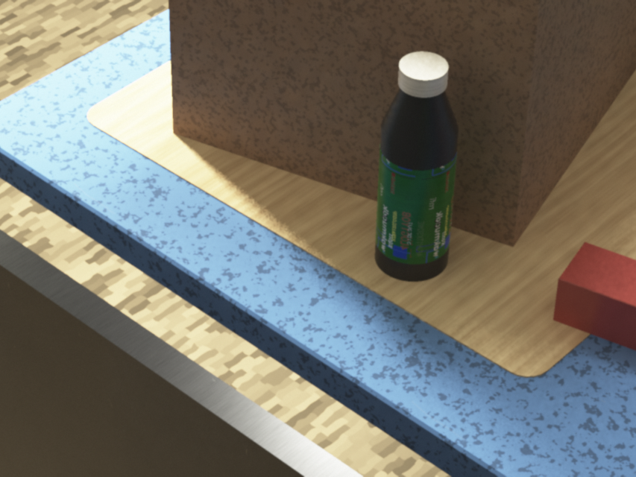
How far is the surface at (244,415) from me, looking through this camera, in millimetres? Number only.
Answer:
1026
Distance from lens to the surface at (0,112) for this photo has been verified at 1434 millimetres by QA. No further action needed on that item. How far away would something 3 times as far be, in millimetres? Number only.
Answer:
4302
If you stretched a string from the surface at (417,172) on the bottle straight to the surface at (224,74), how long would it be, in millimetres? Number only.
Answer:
185
